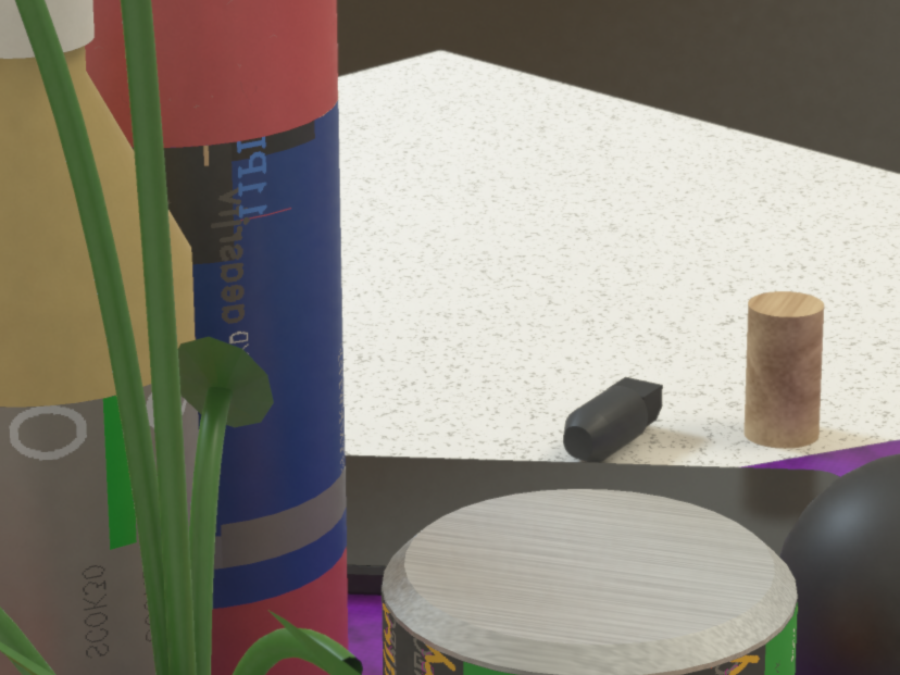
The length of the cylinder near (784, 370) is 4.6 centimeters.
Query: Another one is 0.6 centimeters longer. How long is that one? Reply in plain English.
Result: It works out to 5.2 centimeters.
